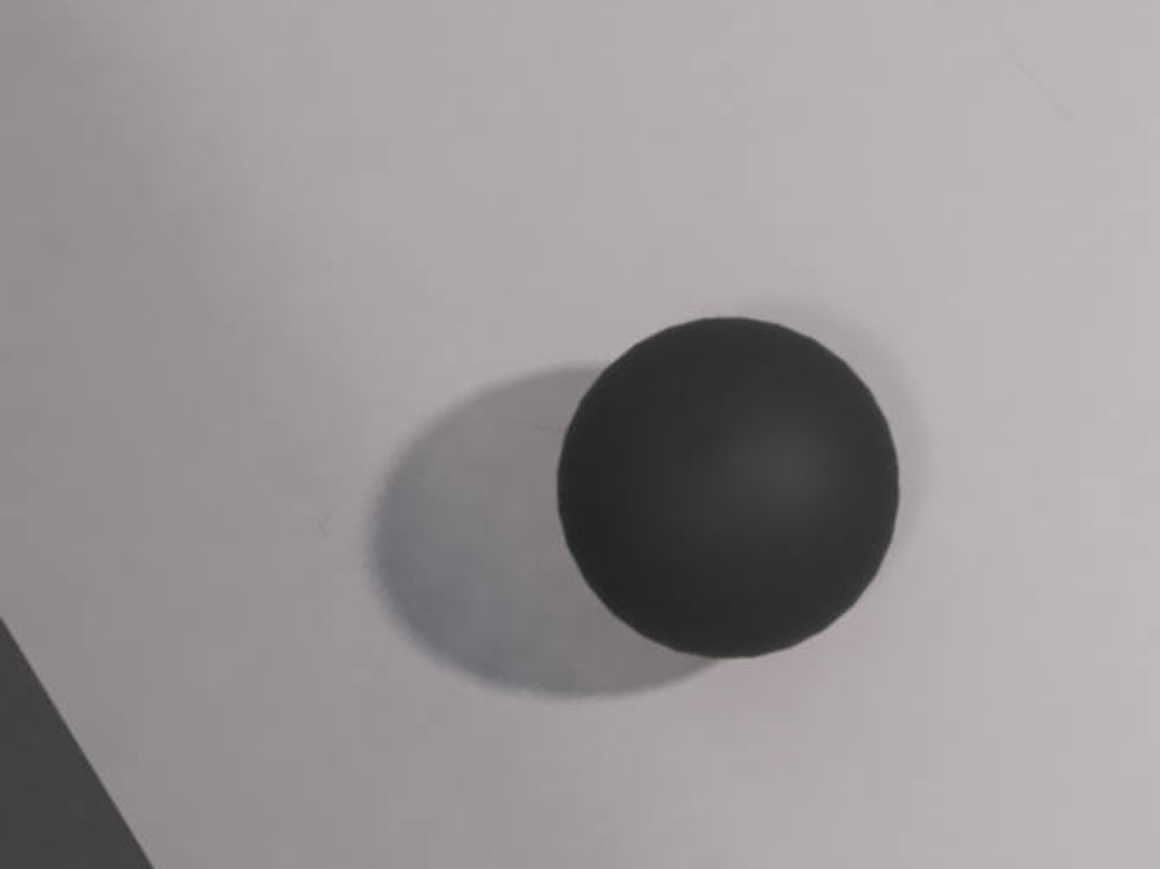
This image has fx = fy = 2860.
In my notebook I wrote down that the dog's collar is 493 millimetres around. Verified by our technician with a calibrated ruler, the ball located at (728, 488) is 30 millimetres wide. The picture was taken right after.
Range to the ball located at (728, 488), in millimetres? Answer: Approximately 243 millimetres
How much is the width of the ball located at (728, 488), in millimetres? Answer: 30 millimetres
